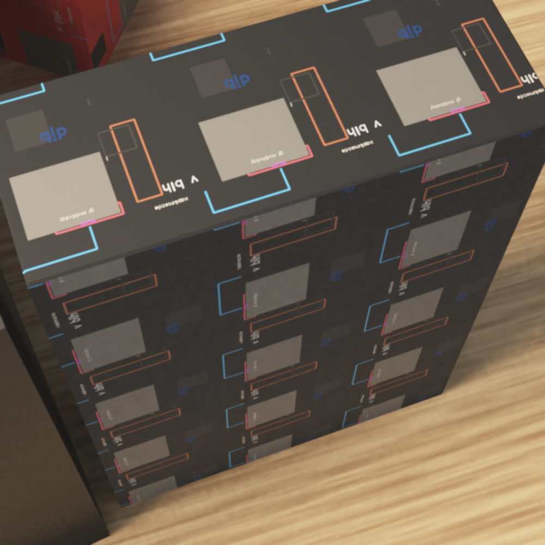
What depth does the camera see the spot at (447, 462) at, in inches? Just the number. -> 18.9
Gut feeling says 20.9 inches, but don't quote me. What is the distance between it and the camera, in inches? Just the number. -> 18.9
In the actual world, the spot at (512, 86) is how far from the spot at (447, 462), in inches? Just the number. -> 8.8
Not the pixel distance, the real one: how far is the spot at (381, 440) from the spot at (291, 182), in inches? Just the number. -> 8.8
